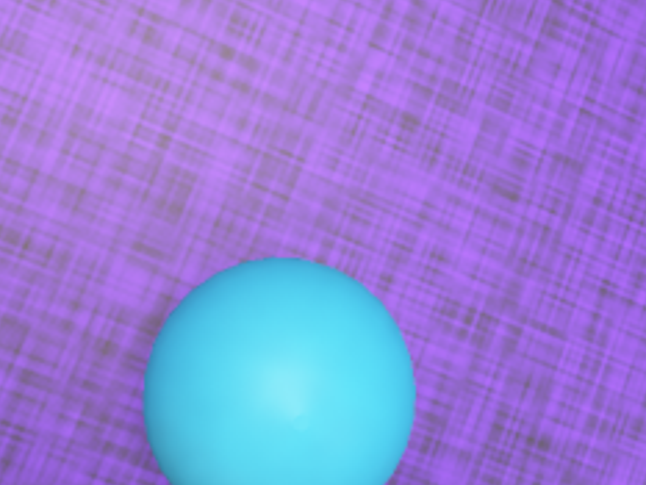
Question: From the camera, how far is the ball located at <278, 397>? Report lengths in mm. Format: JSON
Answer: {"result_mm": 186}

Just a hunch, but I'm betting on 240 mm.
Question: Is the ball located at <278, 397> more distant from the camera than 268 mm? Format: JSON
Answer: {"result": false}

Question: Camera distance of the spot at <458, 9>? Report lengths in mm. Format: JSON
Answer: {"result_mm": 260}

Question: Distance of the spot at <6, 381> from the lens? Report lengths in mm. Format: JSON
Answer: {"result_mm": 240}

